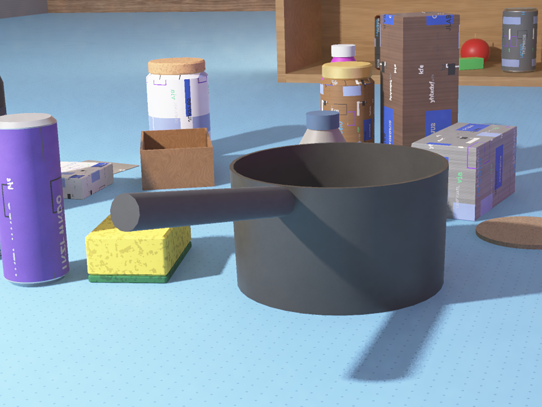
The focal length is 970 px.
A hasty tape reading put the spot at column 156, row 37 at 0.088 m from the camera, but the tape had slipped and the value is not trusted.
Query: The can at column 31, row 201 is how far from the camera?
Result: about 0.759 m
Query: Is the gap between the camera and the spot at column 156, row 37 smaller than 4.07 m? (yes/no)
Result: yes
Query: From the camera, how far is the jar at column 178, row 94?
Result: about 1.216 m
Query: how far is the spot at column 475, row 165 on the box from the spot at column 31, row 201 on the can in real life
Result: about 0.413 m
